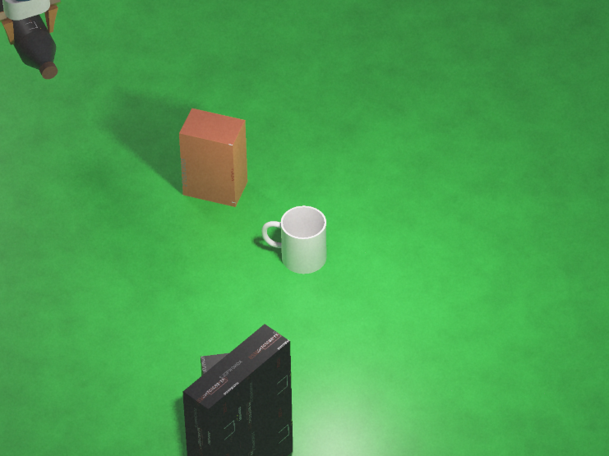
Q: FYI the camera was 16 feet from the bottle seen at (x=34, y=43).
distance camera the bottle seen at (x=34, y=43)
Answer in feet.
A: 16 feet.
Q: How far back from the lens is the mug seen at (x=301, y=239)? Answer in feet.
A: 15.6 feet.
